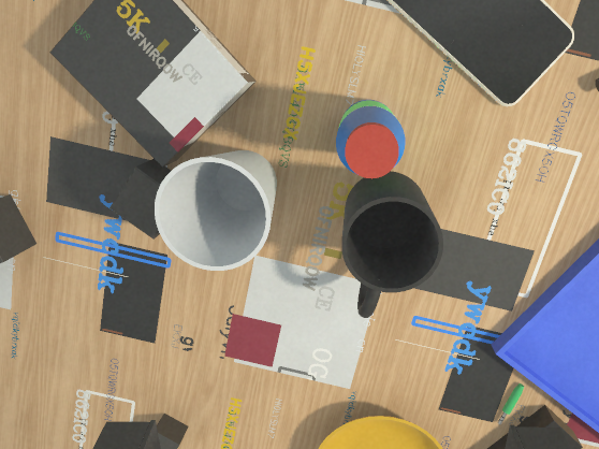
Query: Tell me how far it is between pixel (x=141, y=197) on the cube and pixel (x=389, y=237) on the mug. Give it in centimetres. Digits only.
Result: 19.5
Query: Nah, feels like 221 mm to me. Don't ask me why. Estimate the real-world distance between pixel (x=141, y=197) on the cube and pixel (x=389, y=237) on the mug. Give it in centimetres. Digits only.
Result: 19.5
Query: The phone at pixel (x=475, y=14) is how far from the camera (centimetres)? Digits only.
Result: 37.4
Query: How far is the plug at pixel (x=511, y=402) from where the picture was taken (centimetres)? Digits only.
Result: 45.8
